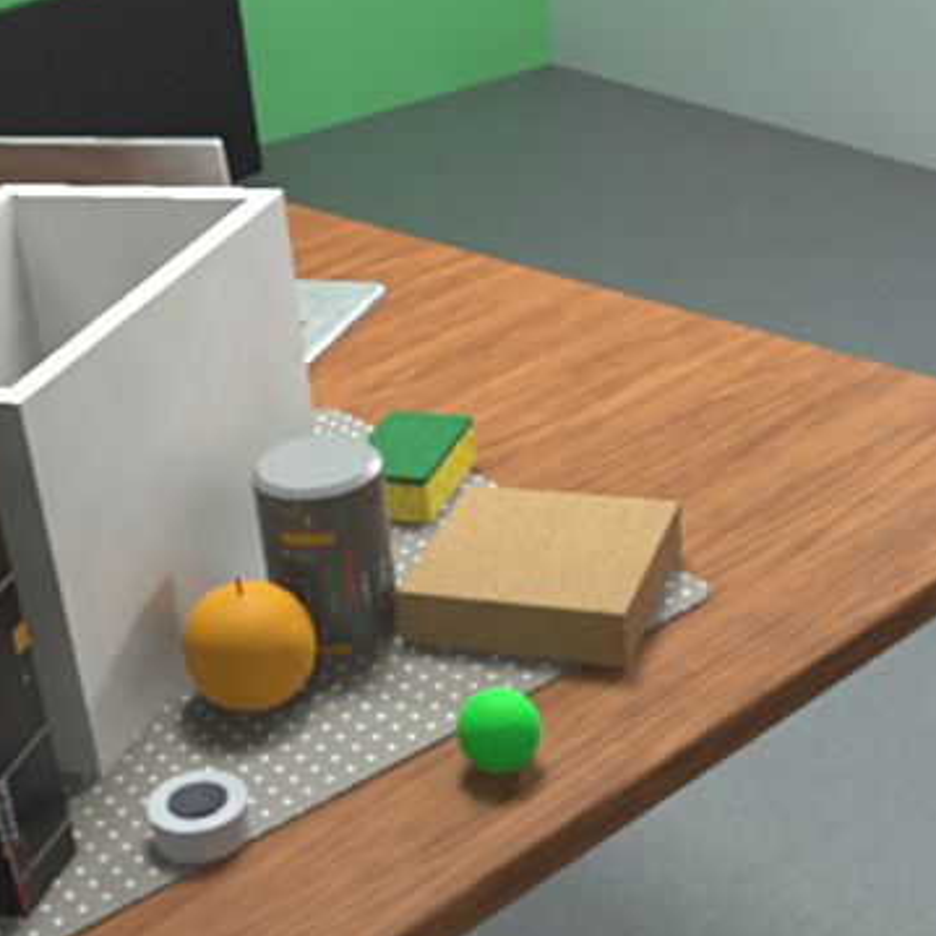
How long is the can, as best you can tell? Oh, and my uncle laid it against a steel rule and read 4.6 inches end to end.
4.6 inches
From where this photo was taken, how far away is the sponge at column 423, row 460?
43.2 inches
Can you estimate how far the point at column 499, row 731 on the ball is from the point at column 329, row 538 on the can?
5.8 inches
